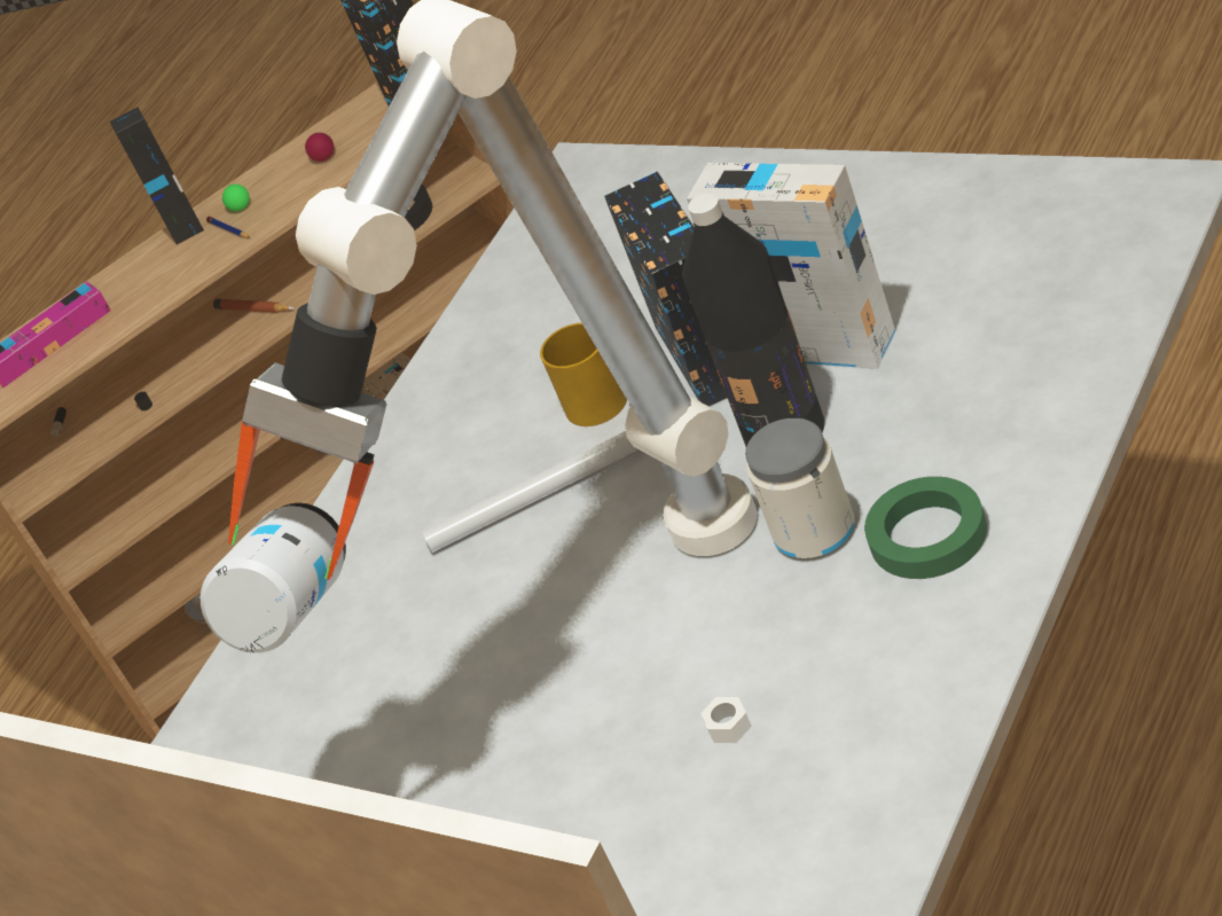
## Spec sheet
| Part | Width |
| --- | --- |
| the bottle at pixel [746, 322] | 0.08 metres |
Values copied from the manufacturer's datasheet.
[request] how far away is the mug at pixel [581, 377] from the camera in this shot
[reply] 2.39 metres.
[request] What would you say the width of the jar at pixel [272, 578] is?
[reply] 0.08 metres.
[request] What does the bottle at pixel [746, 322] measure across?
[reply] 0.08 metres.
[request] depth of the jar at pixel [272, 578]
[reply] 1.88 metres.
